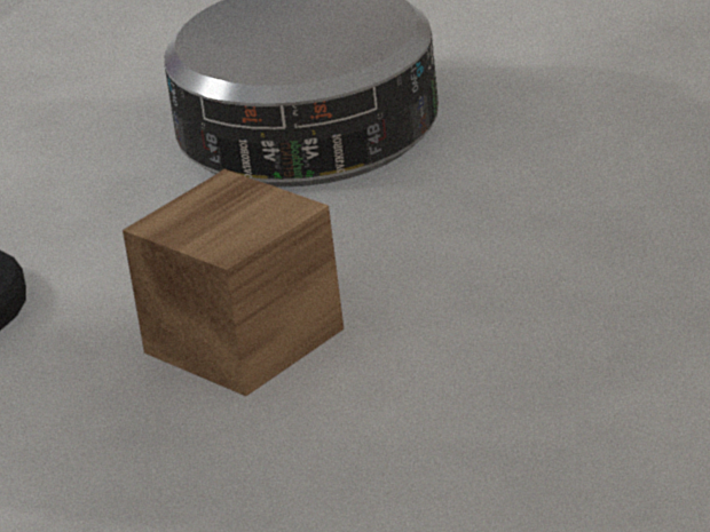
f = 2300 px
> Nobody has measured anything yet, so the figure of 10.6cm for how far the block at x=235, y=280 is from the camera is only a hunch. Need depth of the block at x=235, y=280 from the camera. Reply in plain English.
The depth of the block at x=235, y=280 is 59.6cm.
